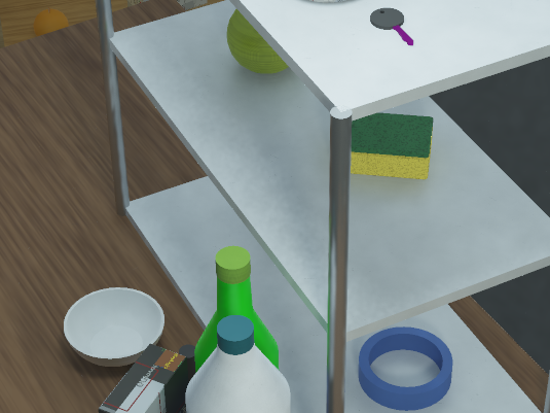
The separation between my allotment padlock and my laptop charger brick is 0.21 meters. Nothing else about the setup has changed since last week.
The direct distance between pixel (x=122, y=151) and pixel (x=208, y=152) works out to 0.28 meters.
